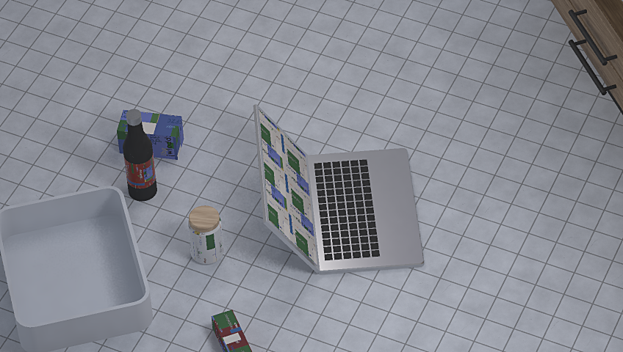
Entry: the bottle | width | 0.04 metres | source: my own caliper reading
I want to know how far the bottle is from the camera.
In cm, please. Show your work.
Real size ≈ 4.0 cm (given)
Endpoints: (124, 157), (153, 153)
Apparent size = sqrt((153 - 124)^2 + (157 - 153)^2) = 29 px
Focal length ≈ 2100 px
Distance from the camera = focal length * real size / apparent size = 2100 * 4.0 / 29 = 289.7 cm
